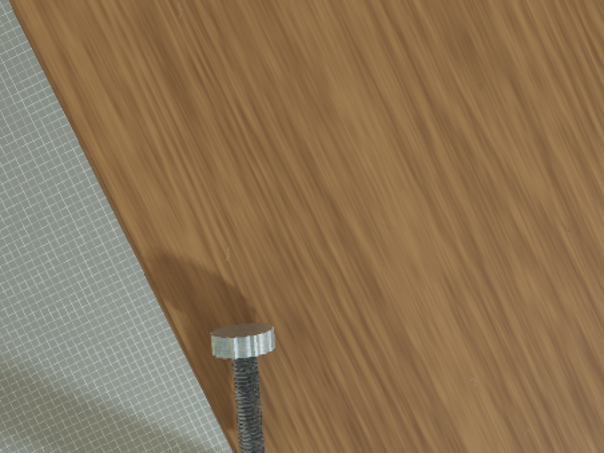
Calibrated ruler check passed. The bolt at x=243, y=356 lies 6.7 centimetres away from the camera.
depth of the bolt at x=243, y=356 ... 6.7 centimetres.
